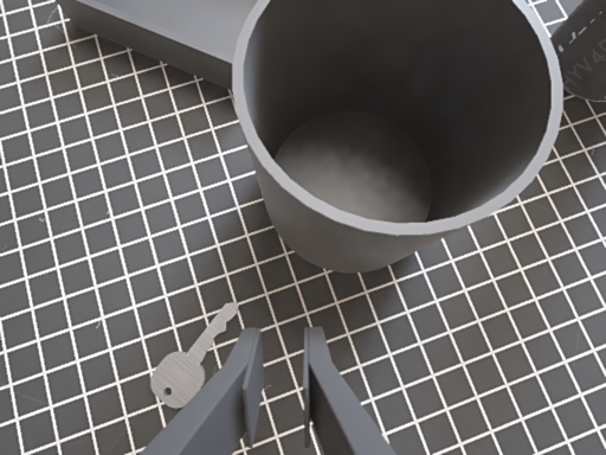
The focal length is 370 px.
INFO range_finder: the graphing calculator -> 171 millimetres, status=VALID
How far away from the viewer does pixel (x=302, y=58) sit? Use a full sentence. Relative to the camera, pixel (x=302, y=58) sits at a depth of 149 millimetres.
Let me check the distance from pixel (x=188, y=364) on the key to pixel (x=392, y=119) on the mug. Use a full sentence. Measured point to point, pixel (x=188, y=364) on the key and pixel (x=392, y=119) on the mug are 162 millimetres apart.
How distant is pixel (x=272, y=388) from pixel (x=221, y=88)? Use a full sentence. Measured in 3D, the distance from pixel (x=221, y=88) to pixel (x=272, y=388) is 163 millimetres.
